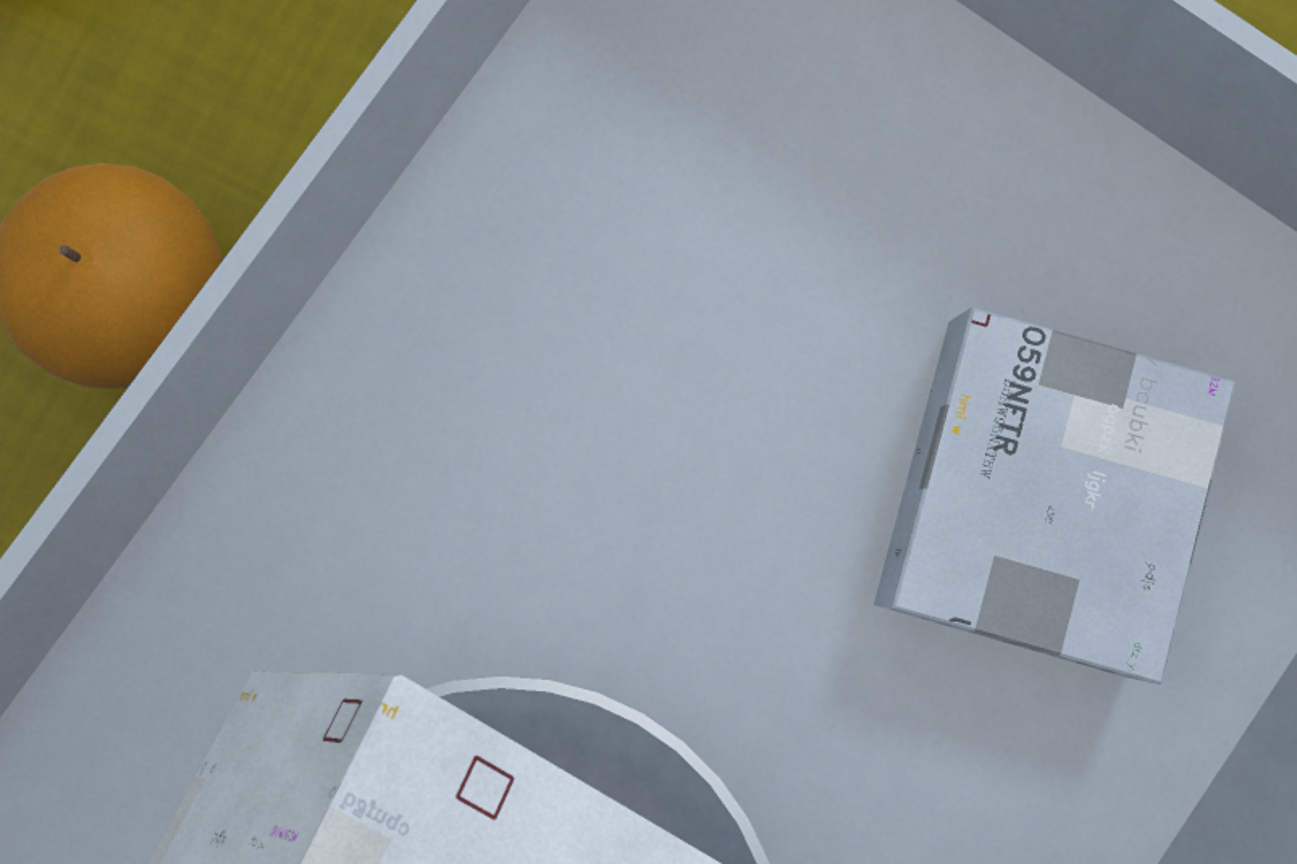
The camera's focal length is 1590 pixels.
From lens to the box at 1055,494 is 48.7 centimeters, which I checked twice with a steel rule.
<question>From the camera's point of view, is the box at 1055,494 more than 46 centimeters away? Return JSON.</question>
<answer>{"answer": true}</answer>
